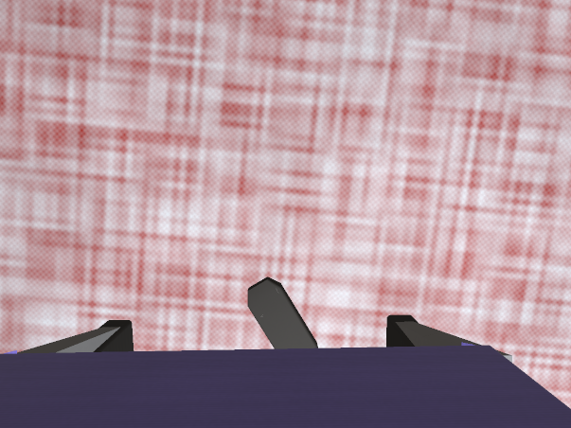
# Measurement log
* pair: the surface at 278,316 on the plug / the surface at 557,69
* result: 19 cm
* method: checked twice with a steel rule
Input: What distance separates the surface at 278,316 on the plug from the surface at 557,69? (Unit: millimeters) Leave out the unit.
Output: 190
